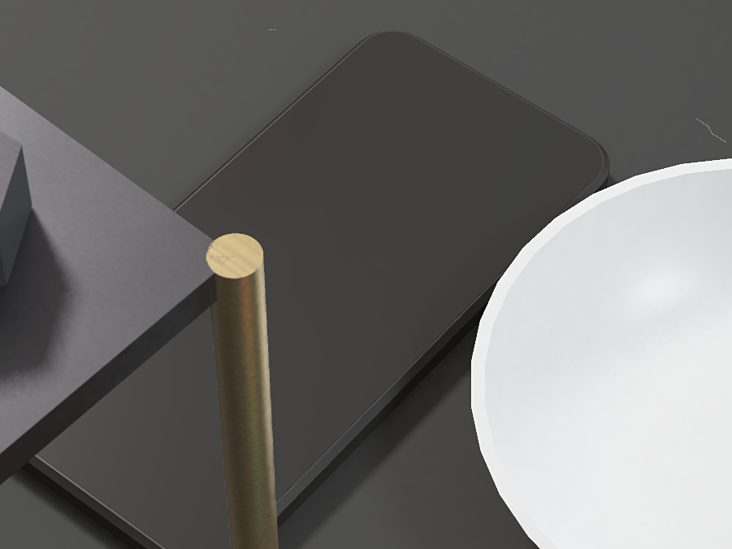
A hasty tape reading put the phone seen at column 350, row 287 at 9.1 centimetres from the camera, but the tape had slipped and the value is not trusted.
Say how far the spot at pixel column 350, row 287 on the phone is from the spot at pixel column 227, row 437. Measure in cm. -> 18.1
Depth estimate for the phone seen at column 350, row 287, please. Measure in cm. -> 54.3
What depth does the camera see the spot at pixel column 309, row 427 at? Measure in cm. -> 51.8
